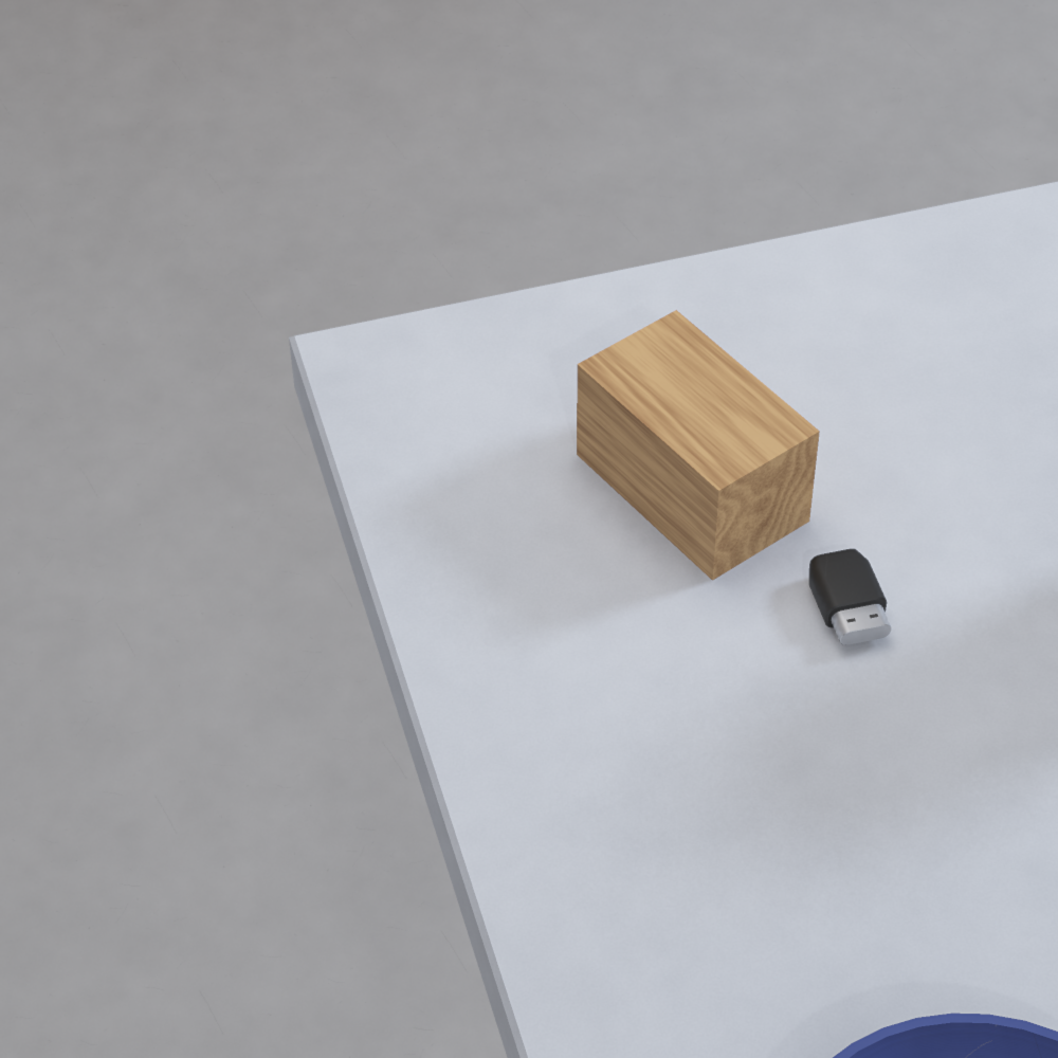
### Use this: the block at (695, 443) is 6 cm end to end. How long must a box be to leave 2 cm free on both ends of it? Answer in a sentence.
Going by the figure you gave, it's 10 cm.

